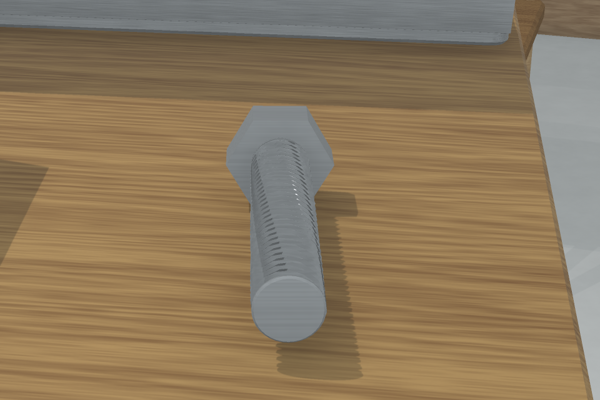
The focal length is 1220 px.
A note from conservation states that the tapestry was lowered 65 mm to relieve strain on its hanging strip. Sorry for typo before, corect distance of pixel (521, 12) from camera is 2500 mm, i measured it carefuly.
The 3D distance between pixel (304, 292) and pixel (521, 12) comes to 2201 mm.
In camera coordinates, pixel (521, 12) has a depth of 2500 mm.
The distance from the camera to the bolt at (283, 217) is 428 mm.
